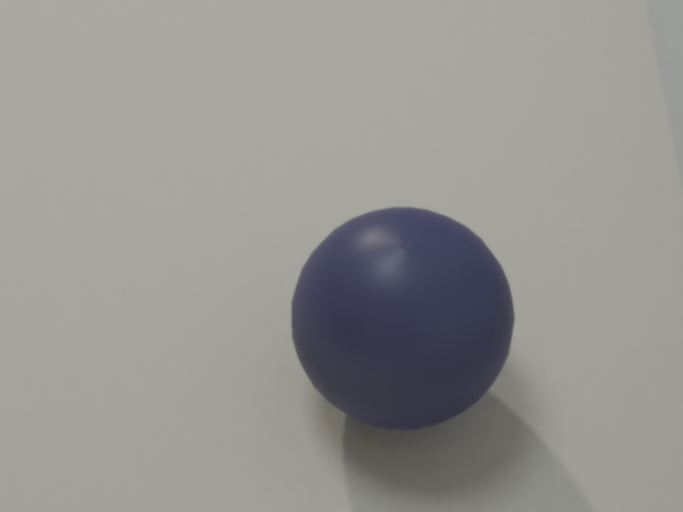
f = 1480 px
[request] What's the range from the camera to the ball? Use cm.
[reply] 29.2 centimetres
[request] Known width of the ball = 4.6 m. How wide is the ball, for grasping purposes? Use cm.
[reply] It looks closer to 4.6 centimetres, so I'd double-check that 4.6 m.
